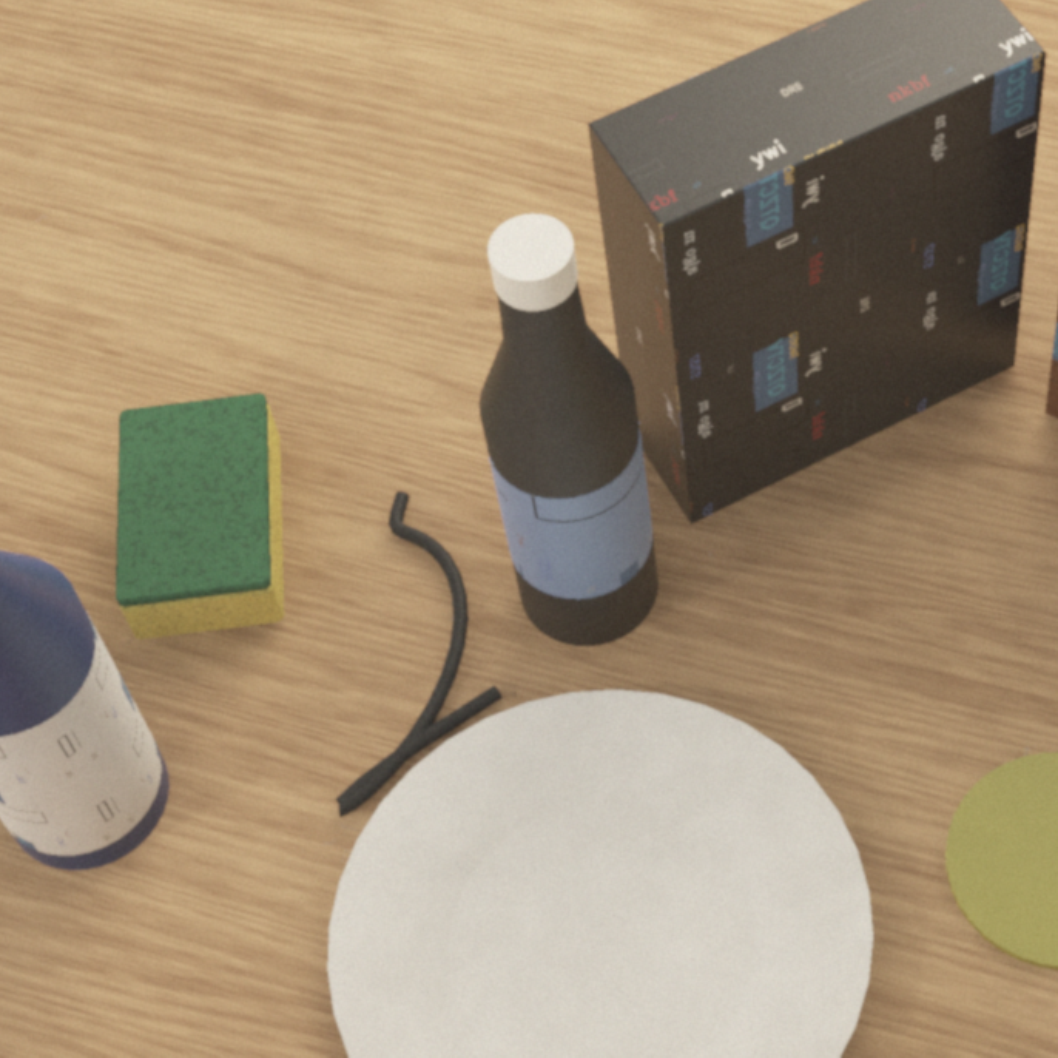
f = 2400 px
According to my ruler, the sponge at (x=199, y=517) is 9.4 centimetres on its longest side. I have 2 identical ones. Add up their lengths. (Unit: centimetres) 18.8 cm
